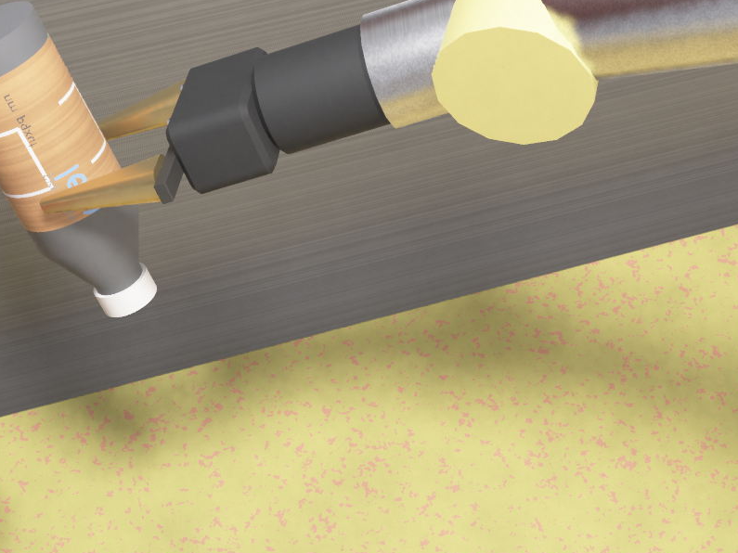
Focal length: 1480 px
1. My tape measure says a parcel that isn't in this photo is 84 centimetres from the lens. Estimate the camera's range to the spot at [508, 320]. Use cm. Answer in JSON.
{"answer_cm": 105.4}
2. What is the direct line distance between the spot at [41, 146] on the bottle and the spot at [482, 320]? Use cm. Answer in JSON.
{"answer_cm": 44.1}
